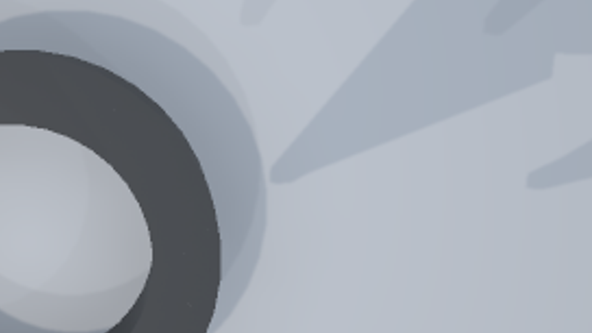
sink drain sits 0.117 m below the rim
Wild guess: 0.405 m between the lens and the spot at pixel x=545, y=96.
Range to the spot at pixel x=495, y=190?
0.242 m
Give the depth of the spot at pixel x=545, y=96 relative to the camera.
0.239 m
